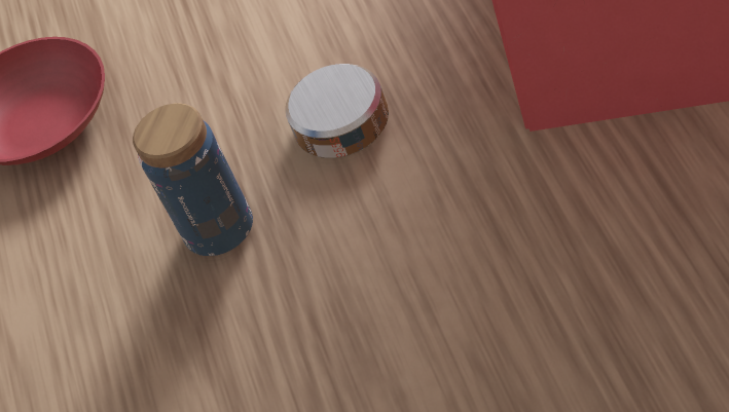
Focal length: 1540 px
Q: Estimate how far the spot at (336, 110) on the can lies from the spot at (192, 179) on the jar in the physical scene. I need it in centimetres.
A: 16 cm
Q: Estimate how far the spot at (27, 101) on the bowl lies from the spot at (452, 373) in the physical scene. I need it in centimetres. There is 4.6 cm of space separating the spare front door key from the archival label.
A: 54.1 cm
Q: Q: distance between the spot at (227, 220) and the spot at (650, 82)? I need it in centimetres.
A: 35.8 cm
